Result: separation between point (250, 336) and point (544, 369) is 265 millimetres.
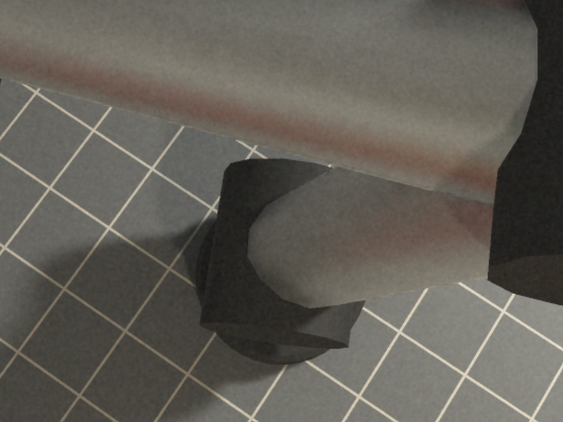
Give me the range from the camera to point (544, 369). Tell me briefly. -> 758 millimetres.
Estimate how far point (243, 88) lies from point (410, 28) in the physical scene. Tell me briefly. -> 75 millimetres
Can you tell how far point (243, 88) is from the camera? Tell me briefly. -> 364 millimetres from the camera.
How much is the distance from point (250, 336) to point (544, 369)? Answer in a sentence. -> The stated value is 265 millimetres.
